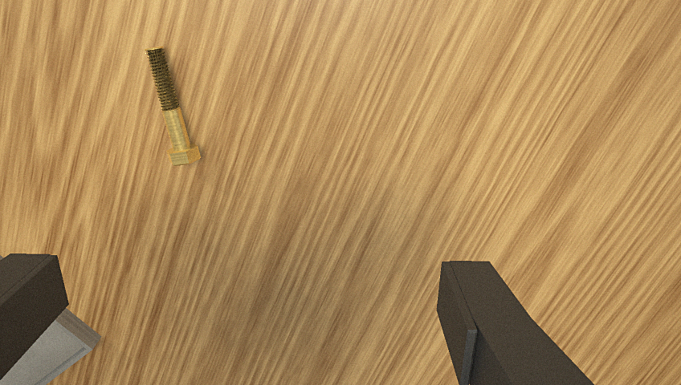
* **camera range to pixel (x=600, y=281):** 24.7 cm
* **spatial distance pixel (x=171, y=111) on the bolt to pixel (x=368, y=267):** 12 cm
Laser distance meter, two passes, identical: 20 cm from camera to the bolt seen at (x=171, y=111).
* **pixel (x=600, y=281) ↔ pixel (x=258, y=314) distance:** 18.1 cm
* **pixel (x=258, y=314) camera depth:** 25.3 cm
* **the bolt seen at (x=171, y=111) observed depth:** 20 cm
